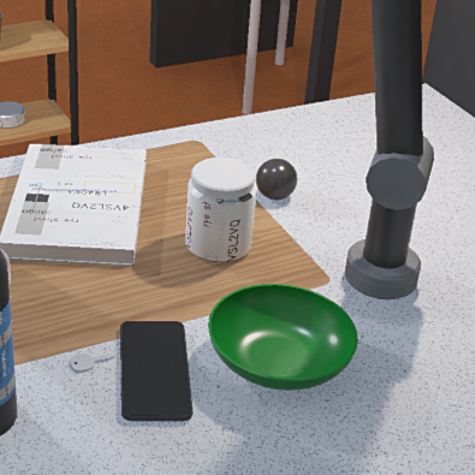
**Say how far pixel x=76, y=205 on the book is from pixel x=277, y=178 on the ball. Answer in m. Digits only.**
0.27

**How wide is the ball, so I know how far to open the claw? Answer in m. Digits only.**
0.05

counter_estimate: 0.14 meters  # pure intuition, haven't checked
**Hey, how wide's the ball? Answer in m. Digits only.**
0.05

